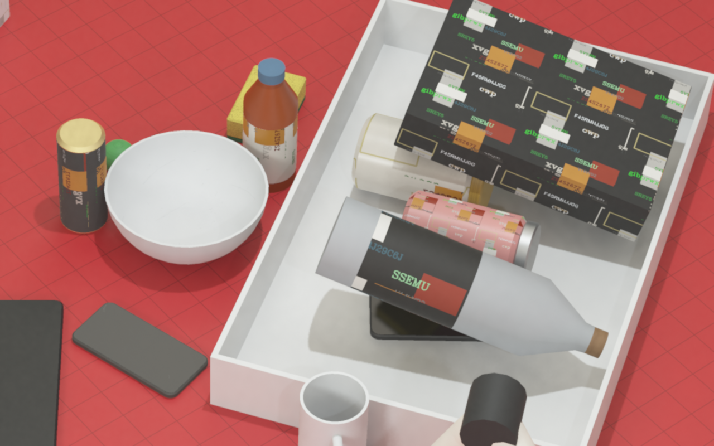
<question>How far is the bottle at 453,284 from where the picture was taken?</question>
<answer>10 feet</answer>
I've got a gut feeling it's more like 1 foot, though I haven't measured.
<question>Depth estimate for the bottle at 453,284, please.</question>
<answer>10 feet</answer>
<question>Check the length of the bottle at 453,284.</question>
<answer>1 foot</answer>
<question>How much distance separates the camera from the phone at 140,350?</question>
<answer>10 feet</answer>
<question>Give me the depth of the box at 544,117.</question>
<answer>11 feet</answer>
